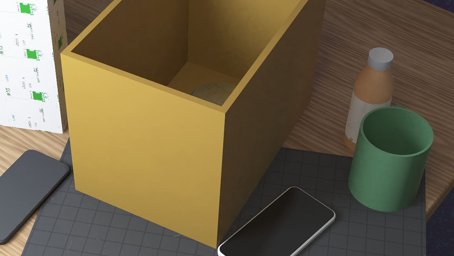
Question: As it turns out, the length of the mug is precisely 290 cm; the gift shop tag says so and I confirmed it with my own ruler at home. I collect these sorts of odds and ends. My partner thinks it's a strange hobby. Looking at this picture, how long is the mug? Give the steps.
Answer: 290 cm can't be right, so I'll go by the picture.
Distance ≈ 107.2 cm
Edges: (373, 209), (404, 108)
Apparent span = √((404 - 373)² + (209 - 108)²) = 106 px
Focal length ≈ 860 px
True span = distance × apparent span / focal length = 107.2 × 106 / 860 = 13.2 cm
